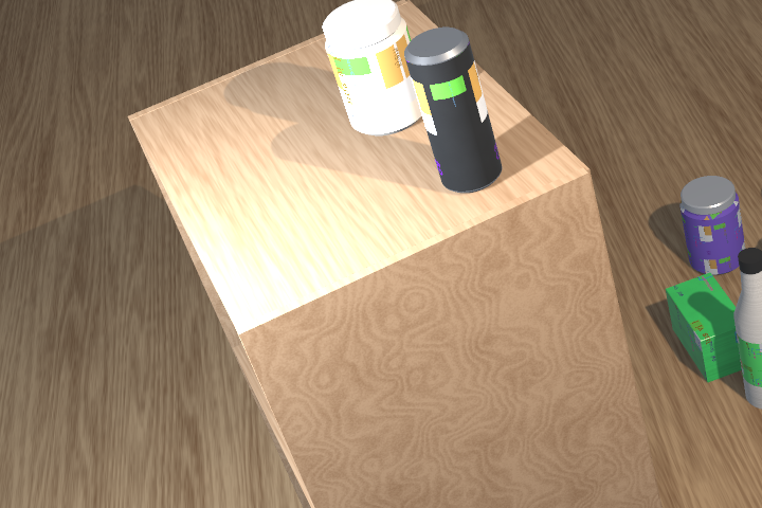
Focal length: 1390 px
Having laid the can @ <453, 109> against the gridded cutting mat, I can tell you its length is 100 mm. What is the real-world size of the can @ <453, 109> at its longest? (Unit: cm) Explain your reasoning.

Real size ≈ 10.0 cm (as stated)
Answer: 10.0 cm
